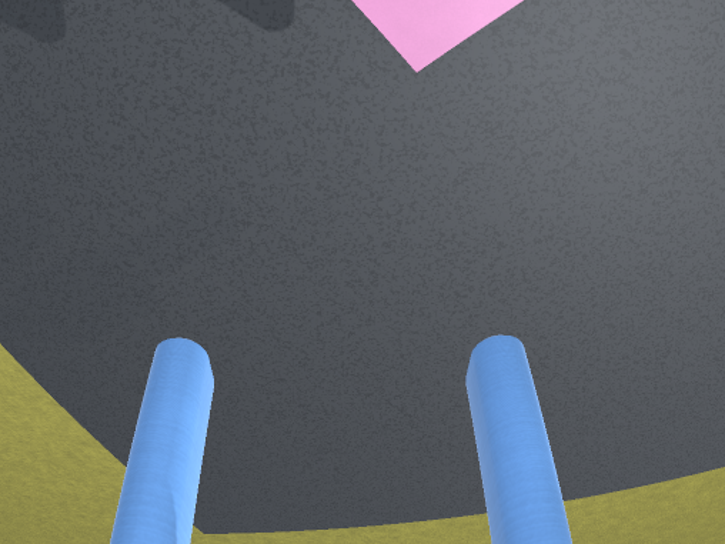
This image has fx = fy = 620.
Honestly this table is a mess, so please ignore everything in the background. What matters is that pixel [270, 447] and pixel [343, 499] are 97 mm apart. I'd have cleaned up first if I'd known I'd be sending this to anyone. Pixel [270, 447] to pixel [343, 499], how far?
97 mm
